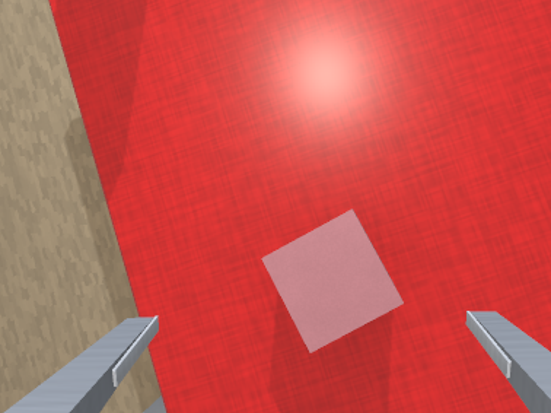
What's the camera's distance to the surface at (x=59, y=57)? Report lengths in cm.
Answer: 99.8 cm
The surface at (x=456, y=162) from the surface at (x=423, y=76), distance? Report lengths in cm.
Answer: 4 cm
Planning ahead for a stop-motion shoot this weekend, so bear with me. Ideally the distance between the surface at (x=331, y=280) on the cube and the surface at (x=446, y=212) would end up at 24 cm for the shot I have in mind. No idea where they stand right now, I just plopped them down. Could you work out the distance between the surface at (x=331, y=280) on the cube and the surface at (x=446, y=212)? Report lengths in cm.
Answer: 6.4 cm
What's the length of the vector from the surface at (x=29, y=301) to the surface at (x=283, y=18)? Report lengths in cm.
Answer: 103.7 cm
